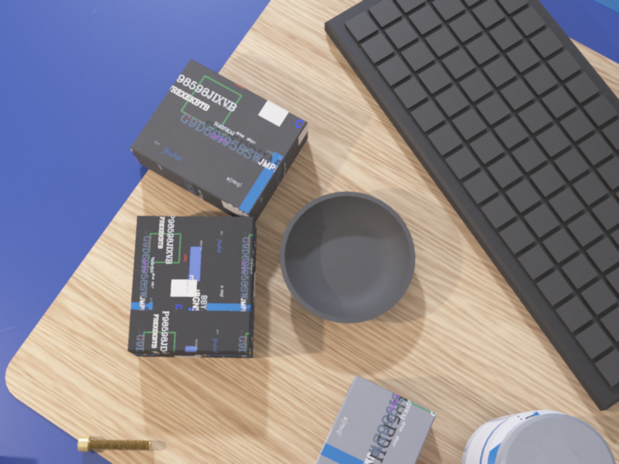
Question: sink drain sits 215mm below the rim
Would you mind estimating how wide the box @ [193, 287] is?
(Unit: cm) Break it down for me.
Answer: Distance ≈ 48.0 cm
Edge pixels: (132, 285), (254, 288)
Size in pixels = √((254 − 132)² + (288 − 285)²) = 122 px
Focal length ≈ 820 px
Actual size = distance × size in pixels ÷ focal length = 48.0 × 122 ÷ 820 = 7.1 cm
